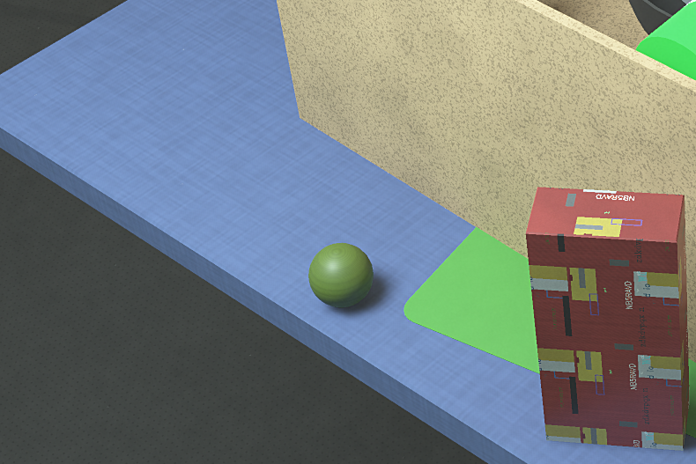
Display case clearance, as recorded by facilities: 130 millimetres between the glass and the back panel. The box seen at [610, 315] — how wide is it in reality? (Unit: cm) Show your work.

Depth: about 101.2 cm
Opposite edges: (535, 320), (686, 316)
Span in pixels = sqrt((686 - 535)^2 + (320 - 316)^2) = 151 px
Focal length: about 1780 px
Real span = depth * span in pixels / focal length = 101.2 * 151 / 1780 = 8.6 cm
